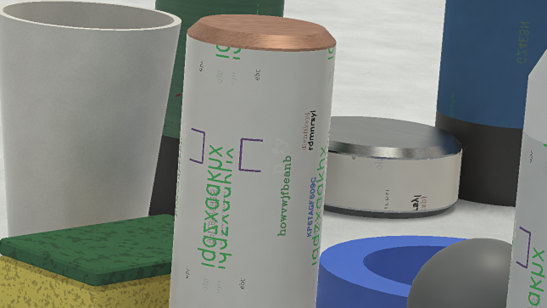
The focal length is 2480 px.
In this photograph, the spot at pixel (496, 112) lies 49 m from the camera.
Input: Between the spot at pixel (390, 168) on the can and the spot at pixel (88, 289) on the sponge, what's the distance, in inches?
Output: approx. 12 in
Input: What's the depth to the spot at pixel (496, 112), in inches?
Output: Roughly 48.6 in. The 49 m figure must have the wrong number or unit.
